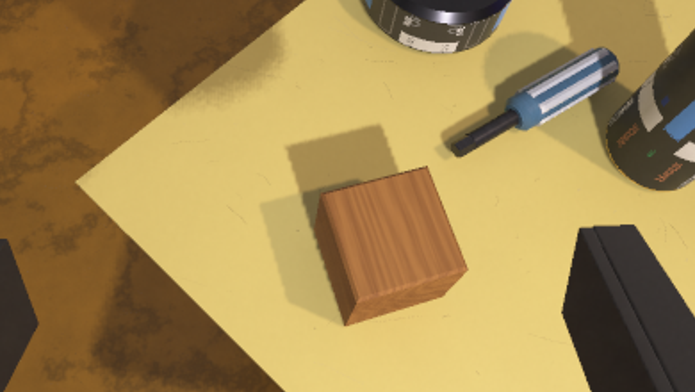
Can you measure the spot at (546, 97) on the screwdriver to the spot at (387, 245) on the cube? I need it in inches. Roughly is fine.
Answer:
5 inches
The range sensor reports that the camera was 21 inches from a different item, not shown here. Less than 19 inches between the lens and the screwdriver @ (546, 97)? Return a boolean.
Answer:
True
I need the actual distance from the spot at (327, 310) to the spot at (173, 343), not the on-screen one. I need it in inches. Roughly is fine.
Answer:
31 inches
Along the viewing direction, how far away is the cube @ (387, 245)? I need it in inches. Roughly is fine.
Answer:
11 inches
